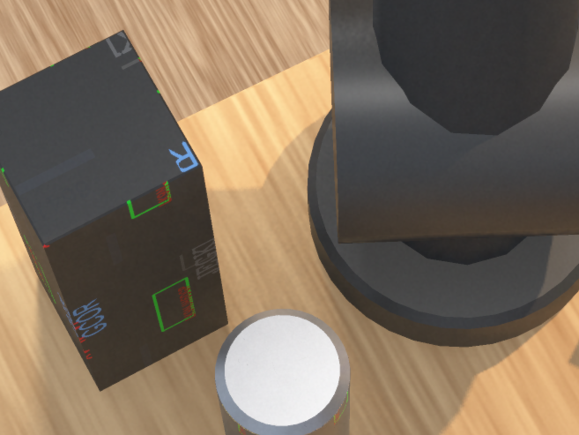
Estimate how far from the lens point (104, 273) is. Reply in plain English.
Relative to the camera, point (104, 273) sits at a depth of 0.823m.
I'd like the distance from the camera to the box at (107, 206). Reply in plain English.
The depth of the box at (107, 206) is 0.774m.
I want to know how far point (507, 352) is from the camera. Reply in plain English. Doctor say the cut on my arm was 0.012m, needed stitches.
Point (507, 352) is at a depth of 0.951m.
